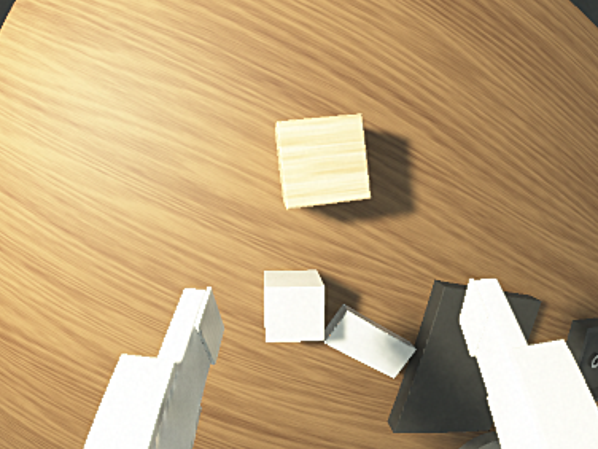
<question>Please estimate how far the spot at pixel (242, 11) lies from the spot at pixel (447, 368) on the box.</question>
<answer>I'd say 13.3 in.</answer>
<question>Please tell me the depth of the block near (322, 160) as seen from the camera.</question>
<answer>It's roughly 9 in from the lens.</answer>
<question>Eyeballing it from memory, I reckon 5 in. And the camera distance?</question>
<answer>Roughly 9 in.</answer>
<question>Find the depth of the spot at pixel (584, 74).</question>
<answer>Maybe 11.3 in.</answer>
